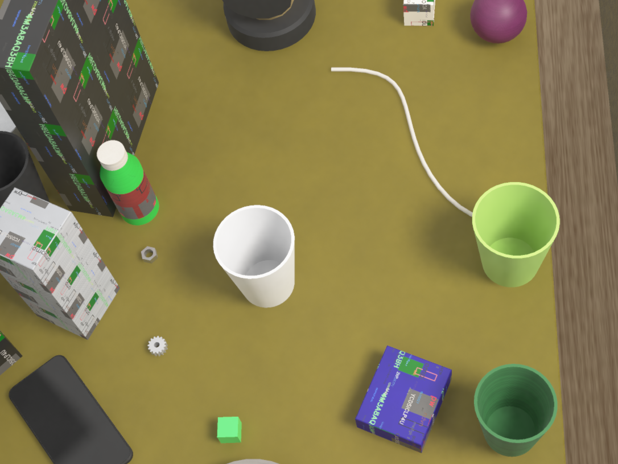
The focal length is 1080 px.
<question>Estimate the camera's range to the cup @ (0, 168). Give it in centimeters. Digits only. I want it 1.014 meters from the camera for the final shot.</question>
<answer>123.9</answer>
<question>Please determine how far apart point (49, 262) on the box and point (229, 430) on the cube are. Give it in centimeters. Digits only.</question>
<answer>24.7</answer>
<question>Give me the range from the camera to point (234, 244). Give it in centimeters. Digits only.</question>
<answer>115.1</answer>
